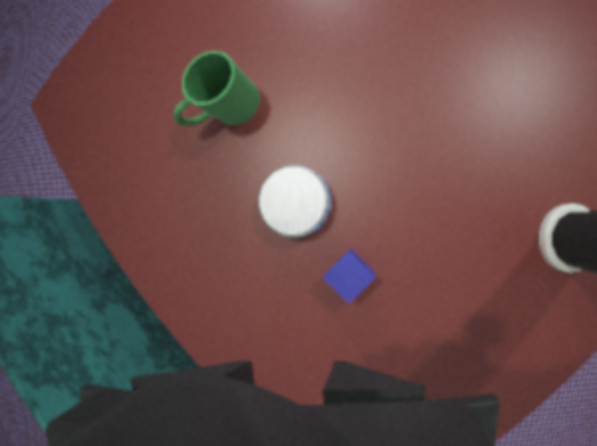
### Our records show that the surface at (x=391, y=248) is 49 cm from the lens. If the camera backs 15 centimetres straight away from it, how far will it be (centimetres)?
64 centimetres

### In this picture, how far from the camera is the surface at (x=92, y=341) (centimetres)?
73 centimetres

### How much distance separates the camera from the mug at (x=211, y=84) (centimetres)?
50.3 centimetres

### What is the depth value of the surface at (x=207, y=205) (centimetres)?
54.5 centimetres

